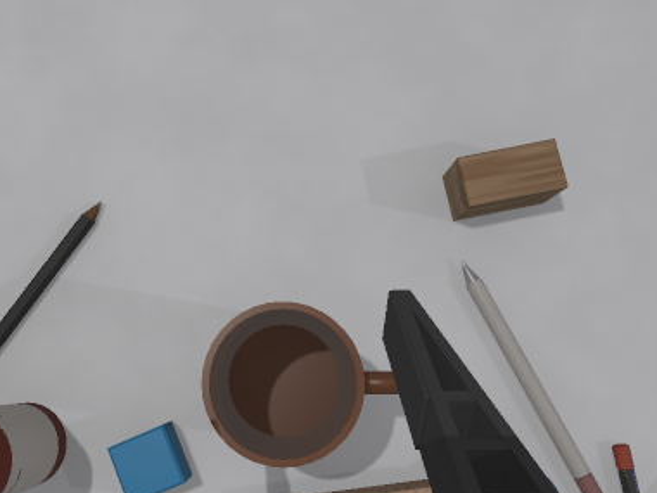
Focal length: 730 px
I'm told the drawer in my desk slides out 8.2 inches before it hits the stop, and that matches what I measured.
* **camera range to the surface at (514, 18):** 17 inches
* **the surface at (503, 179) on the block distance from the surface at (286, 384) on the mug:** 6 inches
